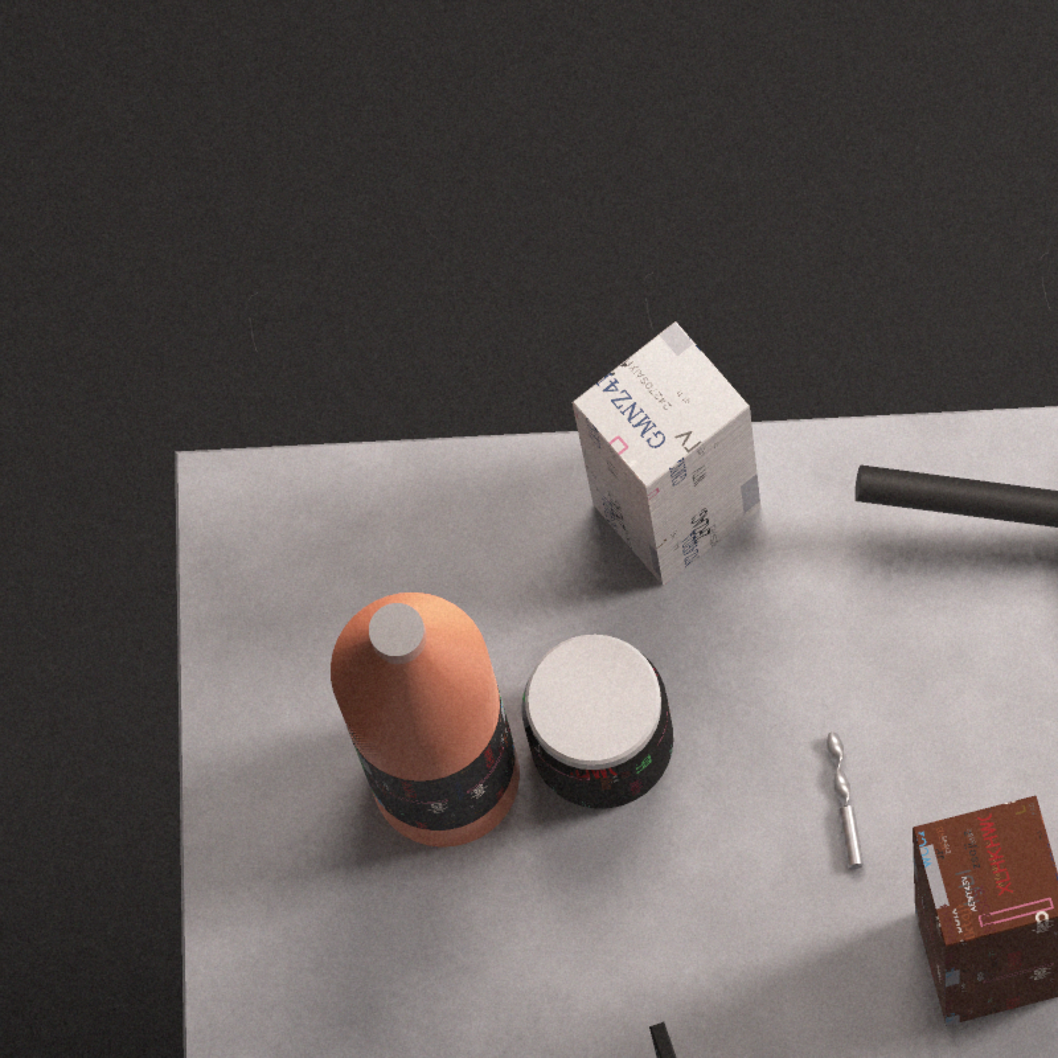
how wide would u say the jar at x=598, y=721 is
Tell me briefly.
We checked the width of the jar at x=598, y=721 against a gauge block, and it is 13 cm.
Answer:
The jar at x=598, y=721 measures 13 cm across.
